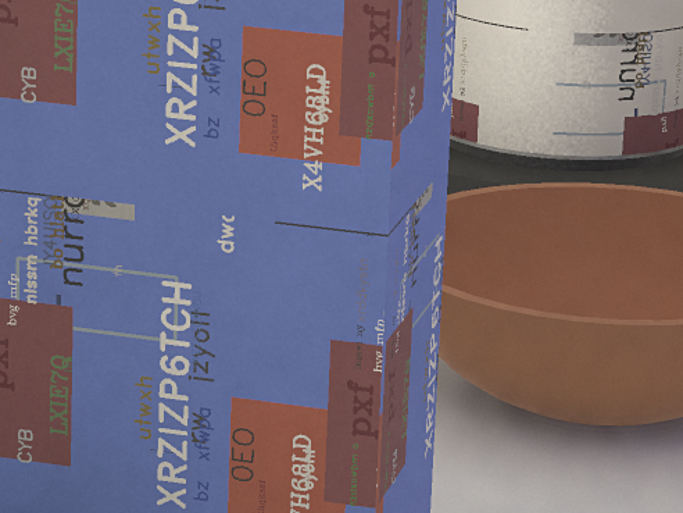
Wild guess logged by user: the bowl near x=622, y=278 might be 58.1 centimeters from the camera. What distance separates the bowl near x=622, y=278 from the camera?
68.9 centimeters
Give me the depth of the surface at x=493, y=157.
79.2 centimeters
